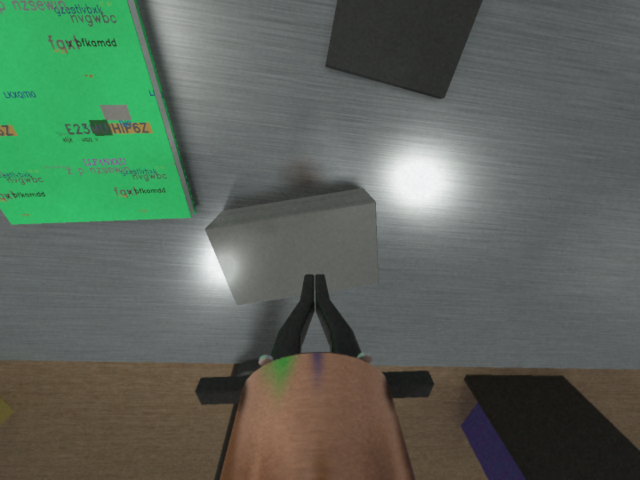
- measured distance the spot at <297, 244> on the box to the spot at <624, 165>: 35.6 cm
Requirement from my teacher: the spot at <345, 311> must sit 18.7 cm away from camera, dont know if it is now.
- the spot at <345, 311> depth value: 31.1 cm
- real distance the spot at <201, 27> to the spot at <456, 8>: 19.2 cm
